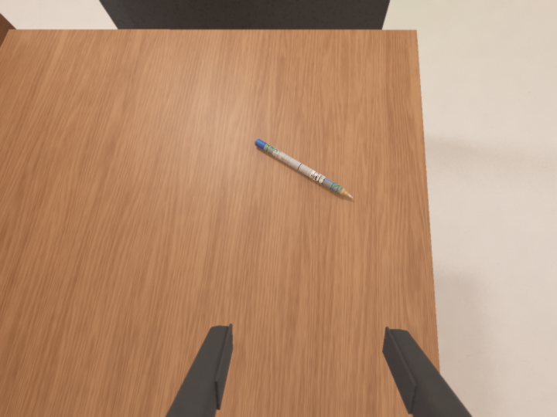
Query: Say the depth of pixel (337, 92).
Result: The depth is 432 mm.
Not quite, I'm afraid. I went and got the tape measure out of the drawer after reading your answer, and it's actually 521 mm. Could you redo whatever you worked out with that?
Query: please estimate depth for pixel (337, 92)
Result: That's given as 521 mm.
